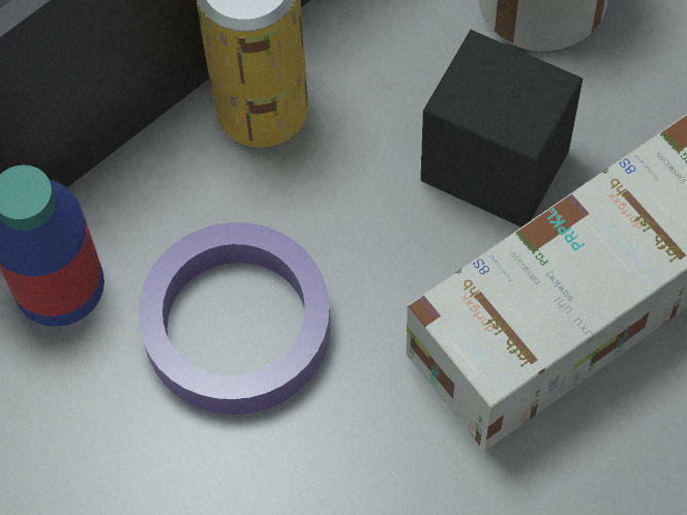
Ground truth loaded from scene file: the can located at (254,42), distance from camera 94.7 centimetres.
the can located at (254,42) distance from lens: 94.7 centimetres
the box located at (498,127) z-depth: 96.4 centimetres
